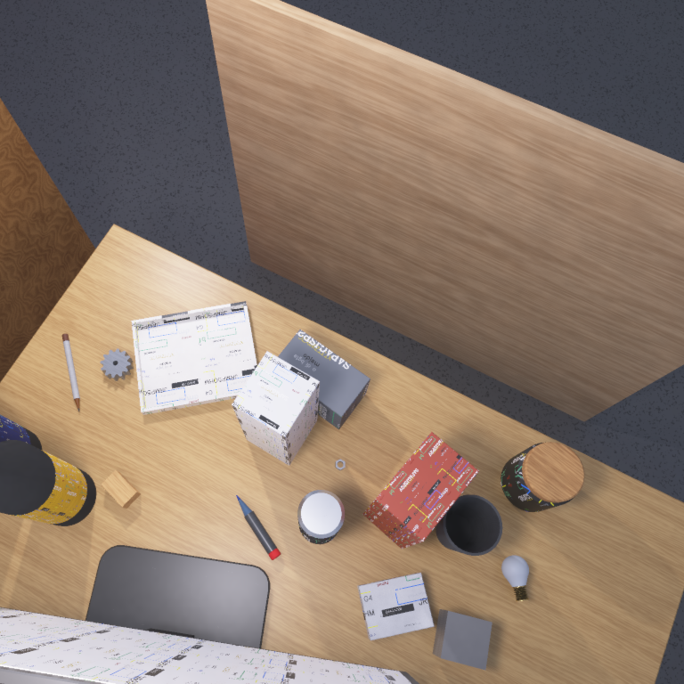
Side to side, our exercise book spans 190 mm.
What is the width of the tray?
The true width of the tray is 167 mm.
